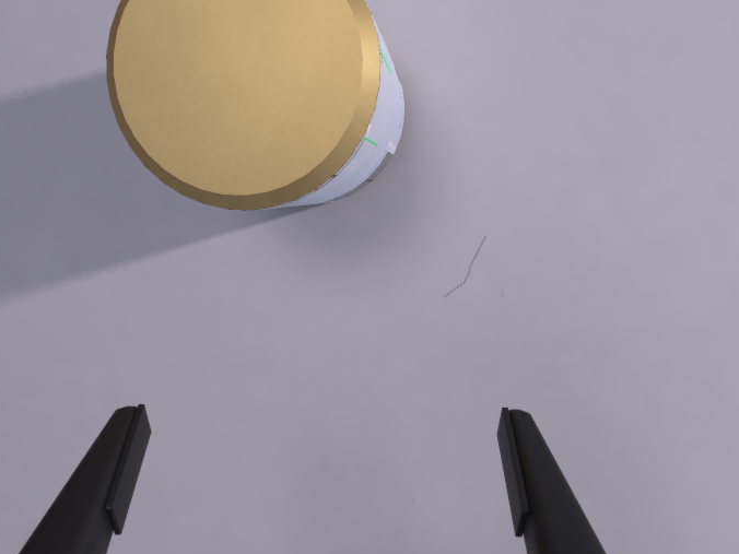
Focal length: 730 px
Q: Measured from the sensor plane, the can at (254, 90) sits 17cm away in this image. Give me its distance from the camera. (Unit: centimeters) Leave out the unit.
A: 17
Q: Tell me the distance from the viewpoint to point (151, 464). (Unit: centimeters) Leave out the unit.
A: 29.2
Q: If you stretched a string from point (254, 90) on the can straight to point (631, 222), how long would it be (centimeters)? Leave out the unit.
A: 15.3
